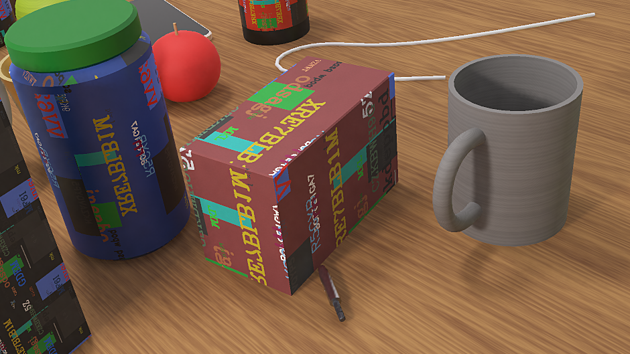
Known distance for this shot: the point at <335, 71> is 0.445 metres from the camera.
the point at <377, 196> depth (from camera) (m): 0.461
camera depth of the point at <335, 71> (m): 0.445
